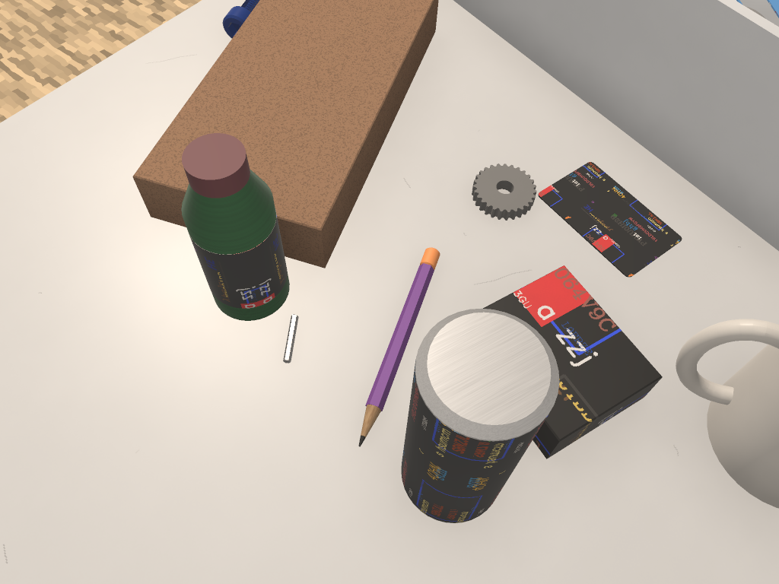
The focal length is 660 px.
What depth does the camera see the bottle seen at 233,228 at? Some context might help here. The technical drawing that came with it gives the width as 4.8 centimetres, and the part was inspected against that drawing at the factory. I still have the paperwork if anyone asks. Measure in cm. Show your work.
Physical span ≈ 4.8 cm, as given
Edge pixels: (191, 242), (276, 211)
Span in the image = √((276 − 191)² + (242 − 211)²) = 90 px
Distance = focal length × physical span / span in the image = 660 × 4.8 / 90 = 35.2 cm
